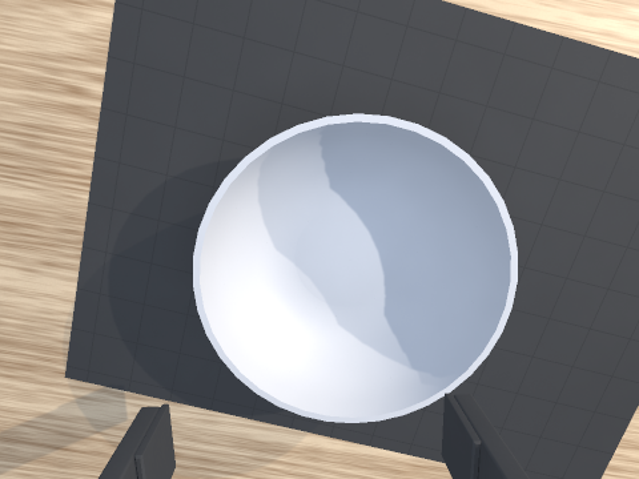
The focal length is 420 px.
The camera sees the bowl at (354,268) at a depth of 214 millimeters.
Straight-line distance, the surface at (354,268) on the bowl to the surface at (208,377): 104 millimeters.
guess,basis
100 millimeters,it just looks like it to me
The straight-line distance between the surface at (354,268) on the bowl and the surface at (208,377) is 104 millimeters.
